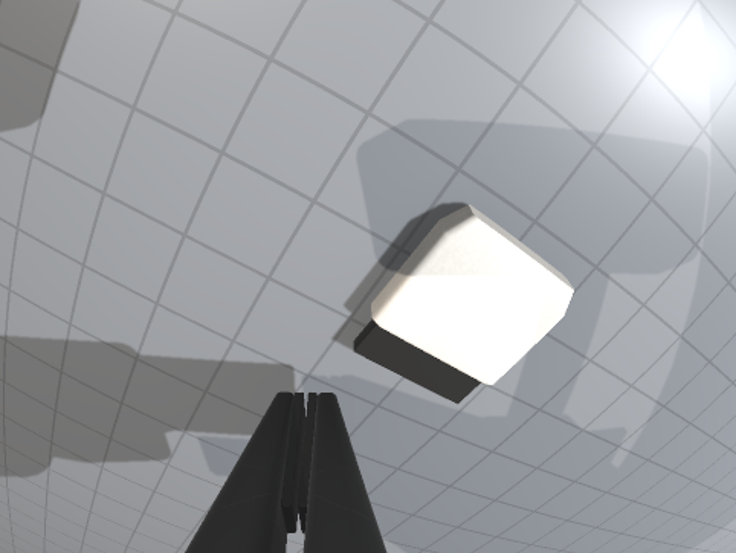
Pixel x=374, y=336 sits 10.3 centimeters from the camera.
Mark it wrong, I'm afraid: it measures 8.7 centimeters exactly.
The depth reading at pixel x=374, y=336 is 8.7 centimeters.
